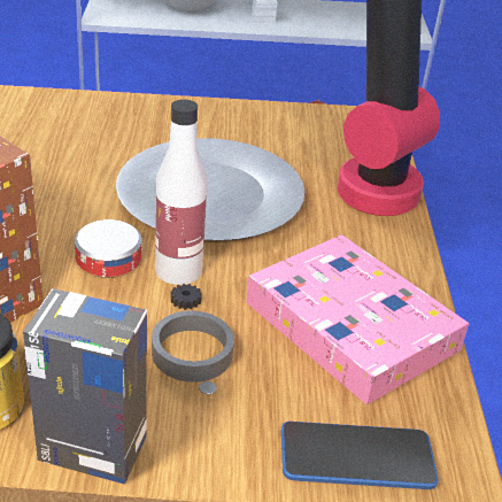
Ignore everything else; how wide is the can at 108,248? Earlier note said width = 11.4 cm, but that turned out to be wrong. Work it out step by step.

Depth ≈ 107.7 cm
Endpoints: (75, 249), (140, 249)
Size in the image = 140 - 75 = 65 px
Focal length ≈ 860 px
Physical size = depth * size in the image / focal length = 107.7 * 65 / 860 = 8.1 cm
